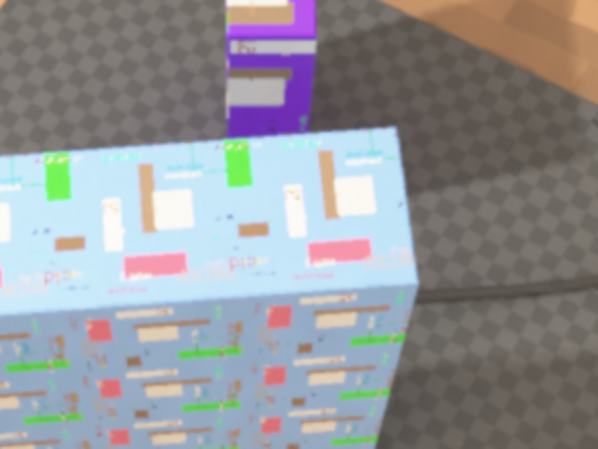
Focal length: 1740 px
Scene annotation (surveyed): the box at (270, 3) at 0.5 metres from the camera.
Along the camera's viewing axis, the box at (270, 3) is 0.5 metres out.
